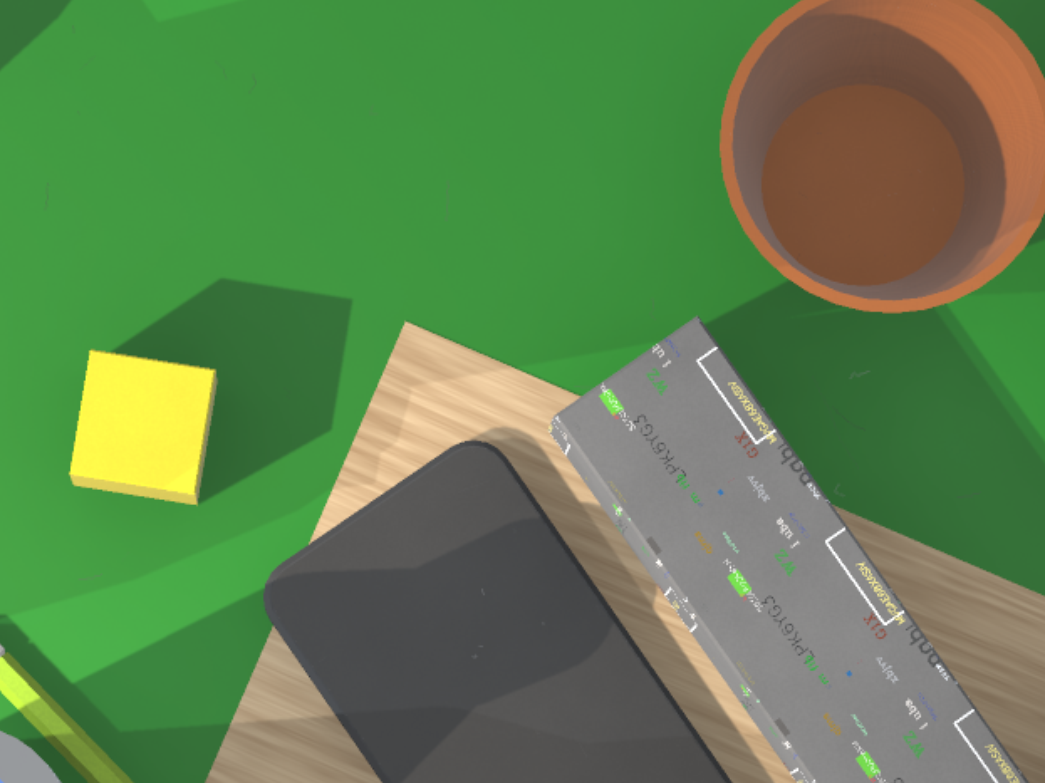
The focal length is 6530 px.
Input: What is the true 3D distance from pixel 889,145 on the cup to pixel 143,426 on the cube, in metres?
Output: 0.2
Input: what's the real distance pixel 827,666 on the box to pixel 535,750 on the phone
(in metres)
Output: 0.08
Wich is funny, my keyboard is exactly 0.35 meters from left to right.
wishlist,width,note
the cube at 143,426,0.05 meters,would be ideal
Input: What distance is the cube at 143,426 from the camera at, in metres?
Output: 1.61
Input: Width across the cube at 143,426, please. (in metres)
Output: 0.03
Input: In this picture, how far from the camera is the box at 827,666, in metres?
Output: 1.6
